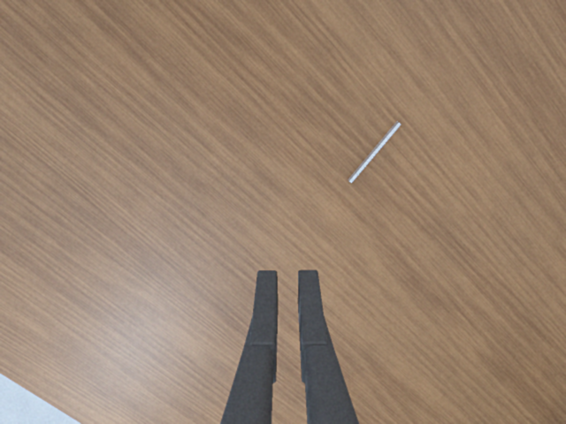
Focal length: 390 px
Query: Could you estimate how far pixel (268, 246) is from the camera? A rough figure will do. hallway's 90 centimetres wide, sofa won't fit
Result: Pixel (268, 246) sits about 38 centimetres away.
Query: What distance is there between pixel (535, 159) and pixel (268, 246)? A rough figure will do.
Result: I'd say 25 centimetres.
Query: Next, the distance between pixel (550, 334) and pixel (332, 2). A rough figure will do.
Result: Roughly 40 centimetres.
